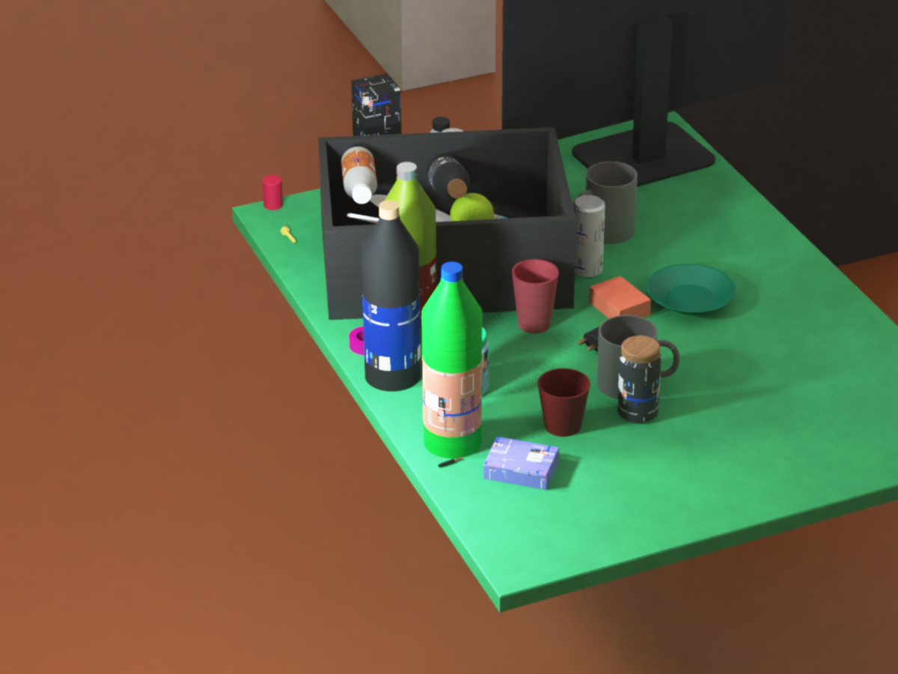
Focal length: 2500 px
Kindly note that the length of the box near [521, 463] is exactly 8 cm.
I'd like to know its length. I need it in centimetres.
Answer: The span of the box near [521, 463] along its longest direction is 8 cm.
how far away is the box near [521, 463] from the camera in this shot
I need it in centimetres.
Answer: The camera is separated from the box near [521, 463] by 287 cm.
